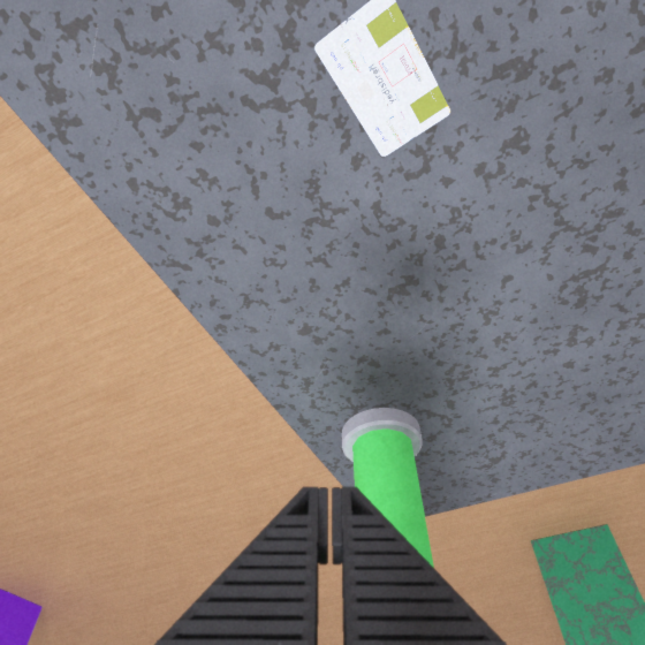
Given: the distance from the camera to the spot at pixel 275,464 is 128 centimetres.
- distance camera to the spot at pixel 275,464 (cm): 128
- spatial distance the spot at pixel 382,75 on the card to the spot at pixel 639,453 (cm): 39.1
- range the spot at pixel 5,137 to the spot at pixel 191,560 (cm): 142.7
